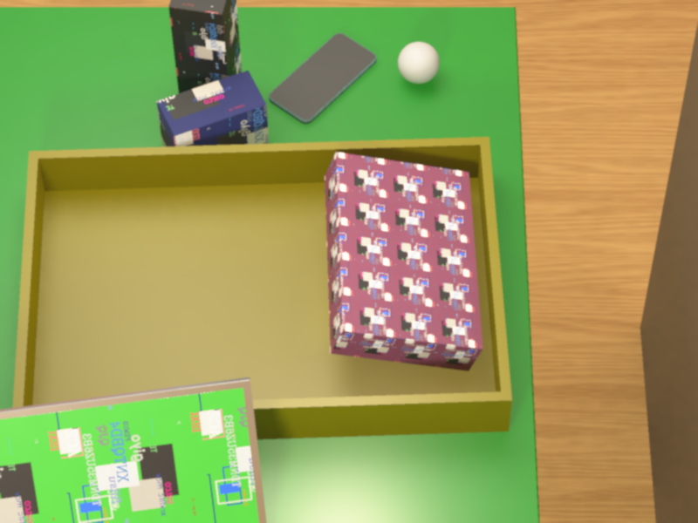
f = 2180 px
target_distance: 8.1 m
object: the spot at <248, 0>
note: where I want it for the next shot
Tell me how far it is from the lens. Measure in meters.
4.2 m
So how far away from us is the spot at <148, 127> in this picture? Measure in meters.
3 m
